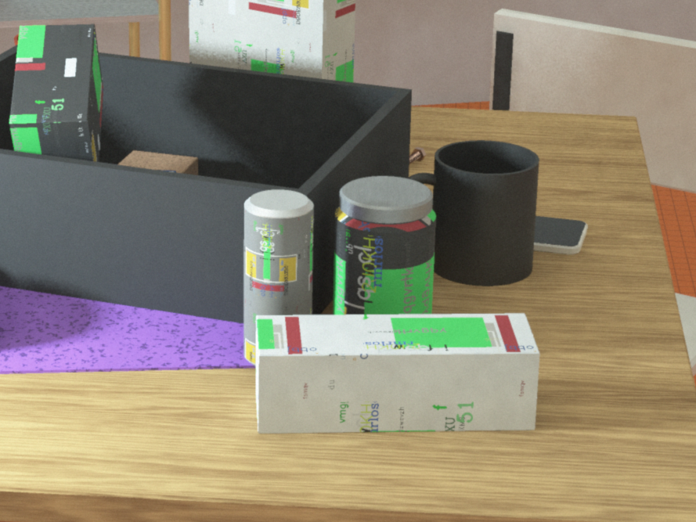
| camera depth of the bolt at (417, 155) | 198 centimeters. |
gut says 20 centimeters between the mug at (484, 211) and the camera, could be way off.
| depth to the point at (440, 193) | 169 centimeters. |
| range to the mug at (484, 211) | 167 centimeters. |
